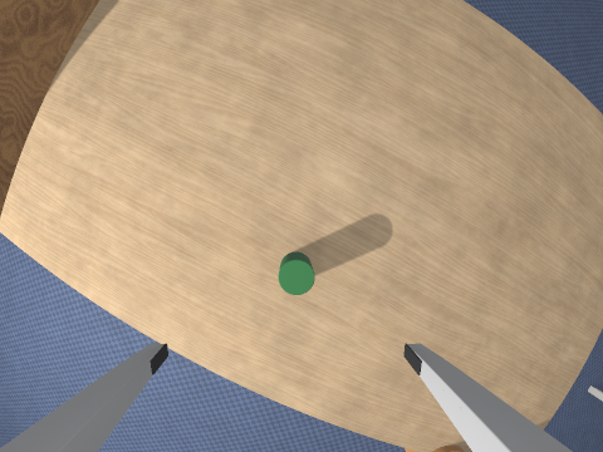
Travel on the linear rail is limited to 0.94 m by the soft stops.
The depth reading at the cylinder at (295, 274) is 0.362 m.
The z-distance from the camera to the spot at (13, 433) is 1.217 m.
